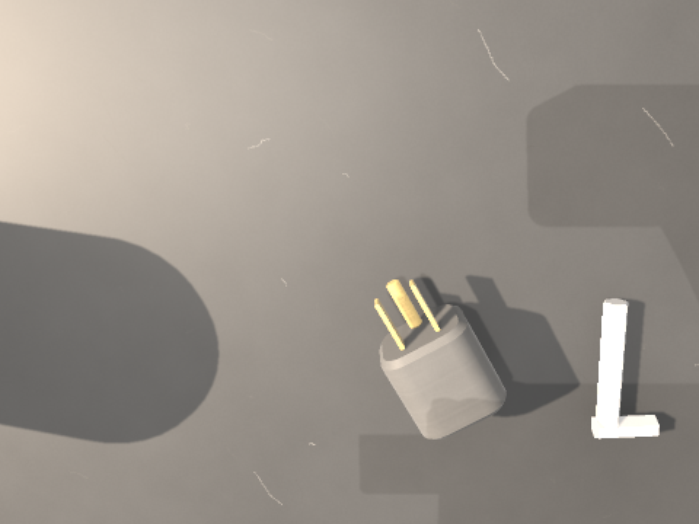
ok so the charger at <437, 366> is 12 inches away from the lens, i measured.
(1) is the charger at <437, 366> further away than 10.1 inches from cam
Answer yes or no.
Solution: yes
